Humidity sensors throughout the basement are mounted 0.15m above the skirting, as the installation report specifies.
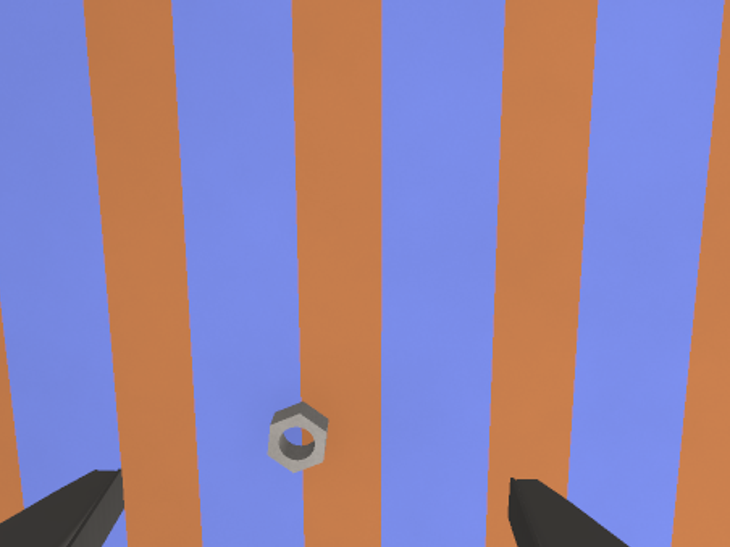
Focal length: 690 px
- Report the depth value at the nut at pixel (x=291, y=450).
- 0.201m
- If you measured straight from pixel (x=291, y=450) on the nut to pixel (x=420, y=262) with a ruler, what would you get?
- 0.067m
